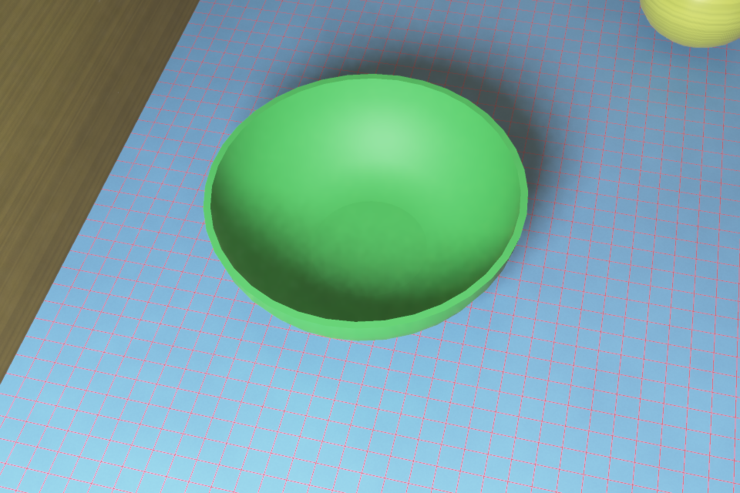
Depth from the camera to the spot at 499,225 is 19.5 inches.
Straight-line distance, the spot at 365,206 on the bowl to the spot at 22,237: 7.3 inches.
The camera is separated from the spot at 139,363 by 19.3 inches.
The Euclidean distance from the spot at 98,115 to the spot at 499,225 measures 9.3 inches.
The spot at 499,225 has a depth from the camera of 19.5 inches.
